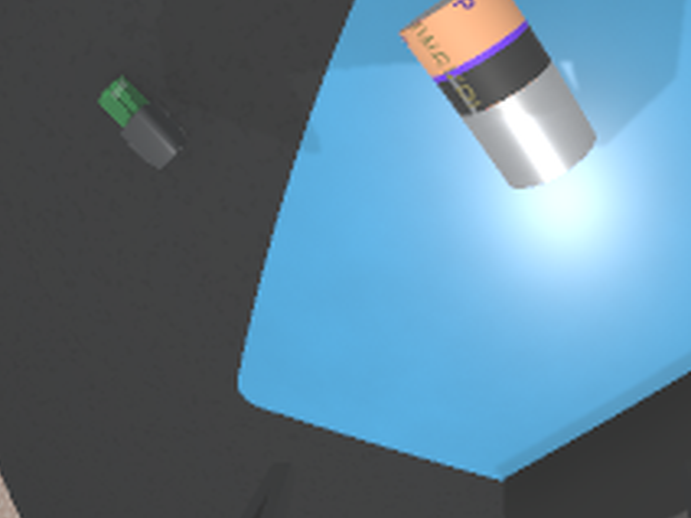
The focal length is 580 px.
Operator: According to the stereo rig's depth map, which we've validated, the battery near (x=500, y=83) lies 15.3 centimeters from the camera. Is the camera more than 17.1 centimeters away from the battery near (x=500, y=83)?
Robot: No
